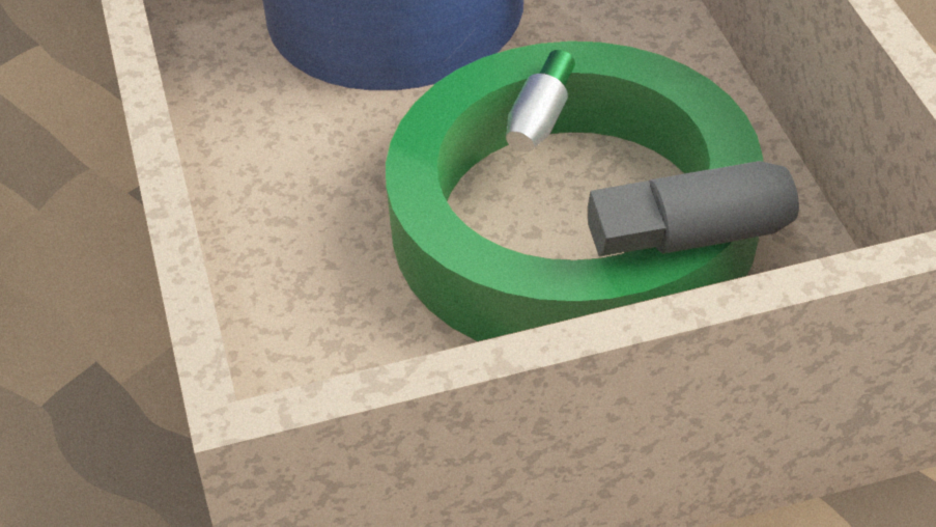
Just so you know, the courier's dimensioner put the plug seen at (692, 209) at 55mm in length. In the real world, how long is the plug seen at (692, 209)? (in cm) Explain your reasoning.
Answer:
Real size ≈ 5.5 cm (from the question)
No estimate is needed, so the answer is 5.5 cm.
